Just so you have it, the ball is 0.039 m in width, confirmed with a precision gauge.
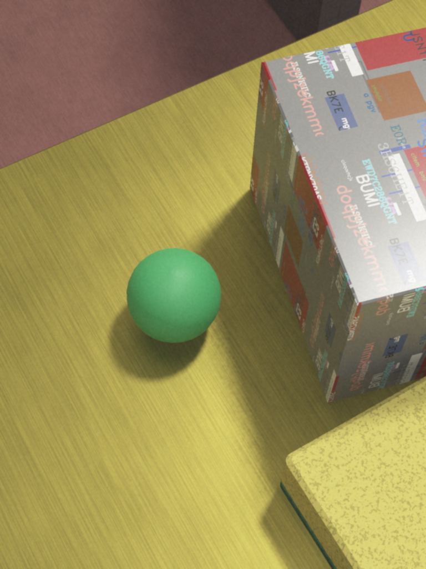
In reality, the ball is 0.039 m wide.
